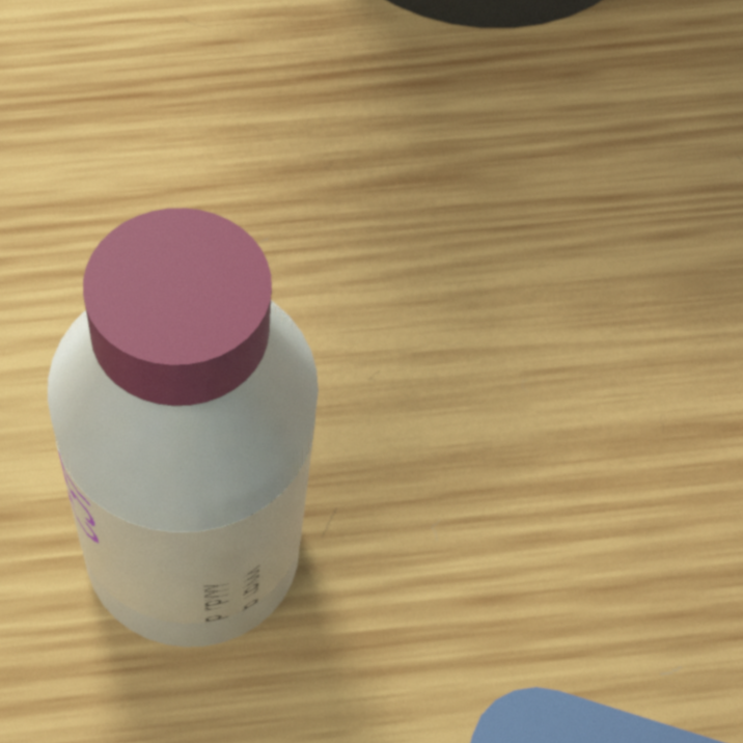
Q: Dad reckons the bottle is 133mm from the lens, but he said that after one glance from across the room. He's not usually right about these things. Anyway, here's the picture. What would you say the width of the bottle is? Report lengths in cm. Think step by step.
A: Distance ≈ 23.5 cm
Edges: (50, 412), (311, 441)
Size in pixels = √((311 - 50)² + (441 - 412)²) = 263 px
Focal length ≈ 1340 px
Real size = distance · size in pixels / focal length = 23.5 · 263 / 1340 = 4.6 cm
